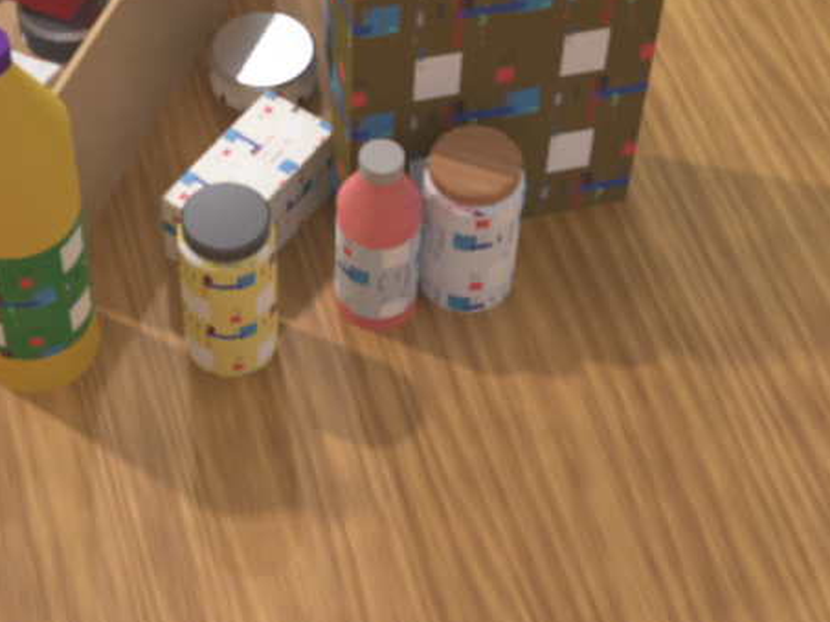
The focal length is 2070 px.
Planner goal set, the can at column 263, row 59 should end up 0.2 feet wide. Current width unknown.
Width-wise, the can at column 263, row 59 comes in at 0.3 feet.
